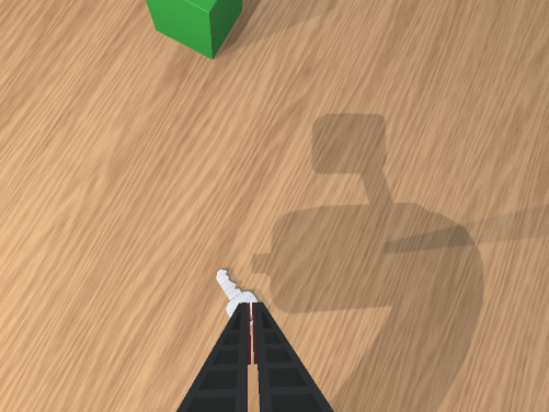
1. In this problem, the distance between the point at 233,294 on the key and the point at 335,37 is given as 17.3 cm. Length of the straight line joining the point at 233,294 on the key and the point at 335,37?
17.3 cm.
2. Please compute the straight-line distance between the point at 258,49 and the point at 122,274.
15.6 cm.
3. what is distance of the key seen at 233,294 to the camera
15.9 cm.
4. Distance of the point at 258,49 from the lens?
17.7 cm.
